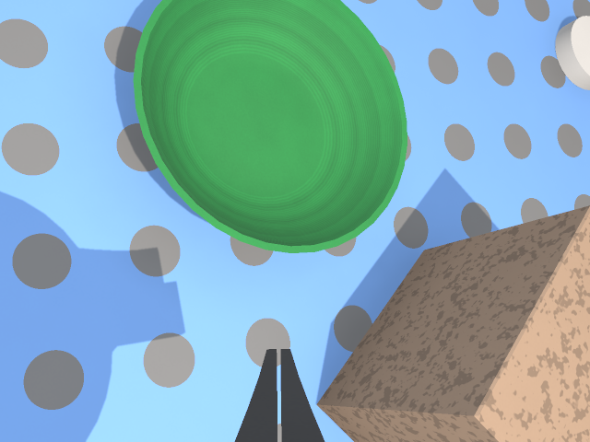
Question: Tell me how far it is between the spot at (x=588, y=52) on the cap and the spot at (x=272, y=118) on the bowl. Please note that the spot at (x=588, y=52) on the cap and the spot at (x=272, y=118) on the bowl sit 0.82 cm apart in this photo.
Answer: About 23.1 cm, going by the photo. Is 0.82 cm a typo?

